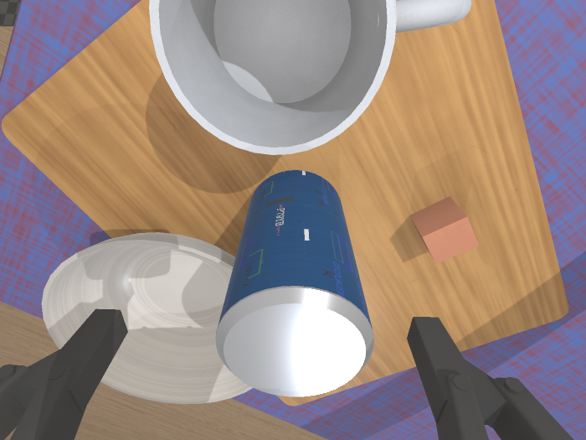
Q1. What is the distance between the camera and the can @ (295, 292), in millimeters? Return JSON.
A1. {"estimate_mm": 121}

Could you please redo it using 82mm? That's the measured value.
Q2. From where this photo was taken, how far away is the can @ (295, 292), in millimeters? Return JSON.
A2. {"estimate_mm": 82}

